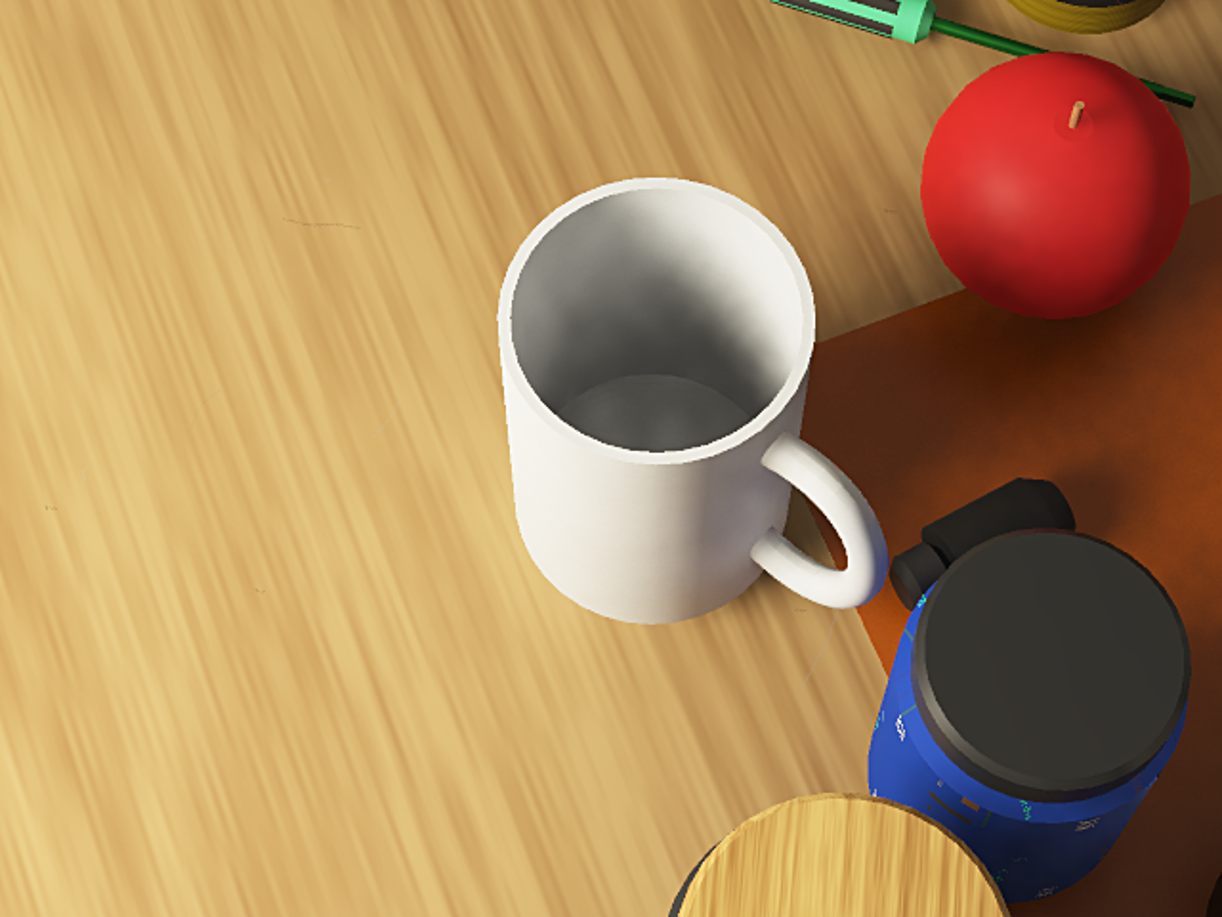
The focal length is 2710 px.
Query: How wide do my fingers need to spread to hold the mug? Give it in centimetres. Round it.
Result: 7cm
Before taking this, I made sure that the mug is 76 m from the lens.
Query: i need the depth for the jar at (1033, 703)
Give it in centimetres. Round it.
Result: 62cm
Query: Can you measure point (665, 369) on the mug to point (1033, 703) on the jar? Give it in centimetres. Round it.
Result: 18cm
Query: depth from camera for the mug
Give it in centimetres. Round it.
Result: I think there's been a mix-up: it looks like 76cm, not 76 m.
